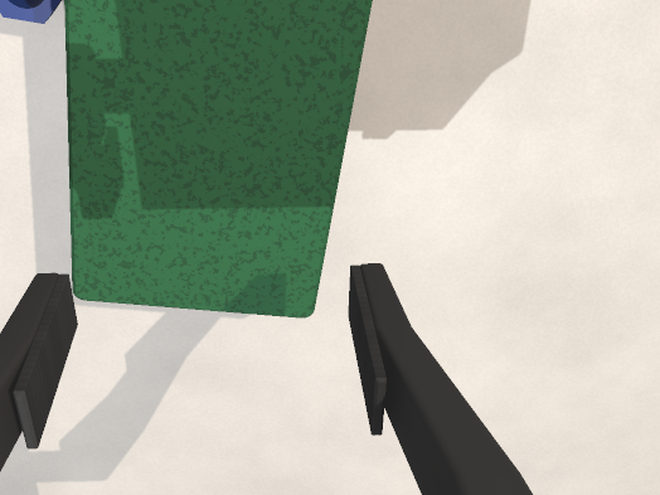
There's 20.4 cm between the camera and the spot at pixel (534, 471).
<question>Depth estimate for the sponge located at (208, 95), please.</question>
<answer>The depth is 11.6 cm.</answer>
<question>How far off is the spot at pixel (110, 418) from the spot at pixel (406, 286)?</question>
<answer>Straight line: 8 cm.</answer>
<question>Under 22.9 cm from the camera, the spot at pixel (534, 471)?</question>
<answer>Yes</answer>
